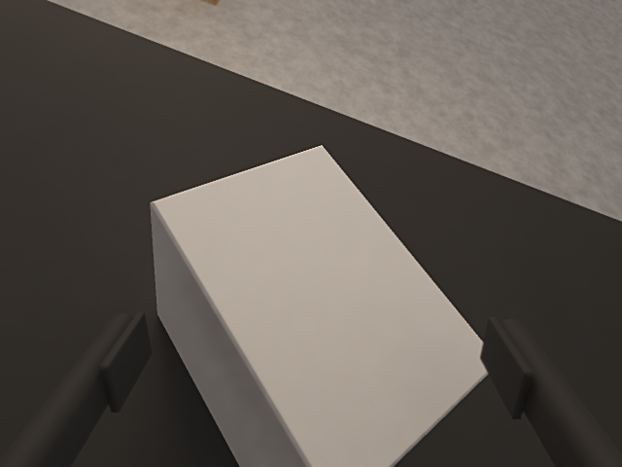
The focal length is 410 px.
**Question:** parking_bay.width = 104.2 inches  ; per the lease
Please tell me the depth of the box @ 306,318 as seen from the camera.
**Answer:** ~4.2 inches

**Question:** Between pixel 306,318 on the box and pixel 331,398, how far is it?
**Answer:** ~0.8 inches

